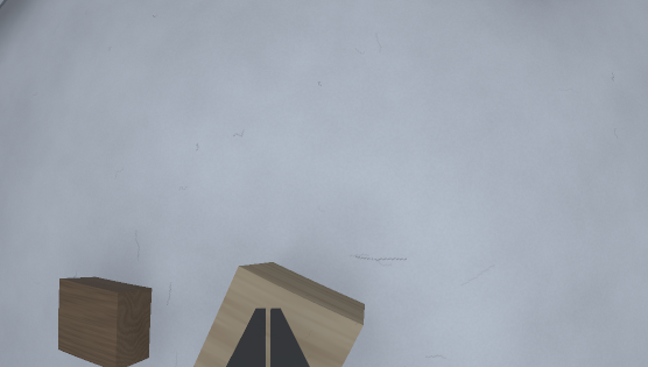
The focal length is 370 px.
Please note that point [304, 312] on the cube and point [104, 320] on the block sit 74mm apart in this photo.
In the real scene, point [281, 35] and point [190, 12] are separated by 47mm, point to point.
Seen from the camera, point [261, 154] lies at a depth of 131mm.
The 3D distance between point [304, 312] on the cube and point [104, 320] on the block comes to 74mm.
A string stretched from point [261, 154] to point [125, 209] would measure 62mm.
